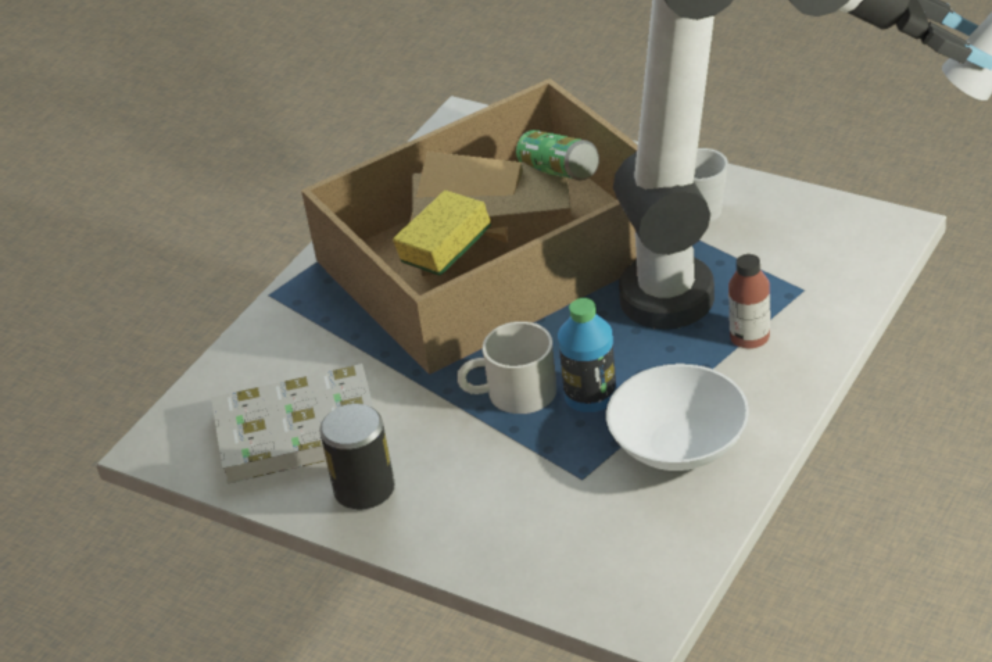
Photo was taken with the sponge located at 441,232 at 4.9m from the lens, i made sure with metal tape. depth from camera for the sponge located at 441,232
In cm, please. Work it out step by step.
Depth = 490.0 cm (given)
Answer: 490.0 cm
